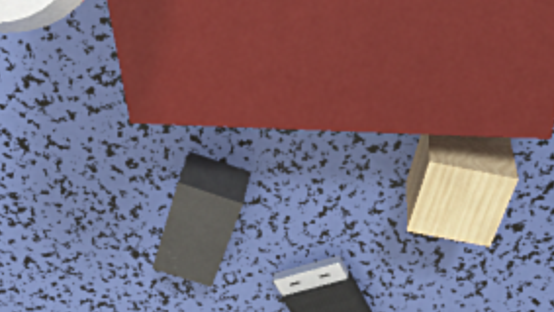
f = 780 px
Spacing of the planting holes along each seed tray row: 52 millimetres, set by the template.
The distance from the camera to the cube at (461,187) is 289 millimetres.
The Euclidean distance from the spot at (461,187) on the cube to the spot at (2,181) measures 203 millimetres.
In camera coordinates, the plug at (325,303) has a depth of 363 millimetres.
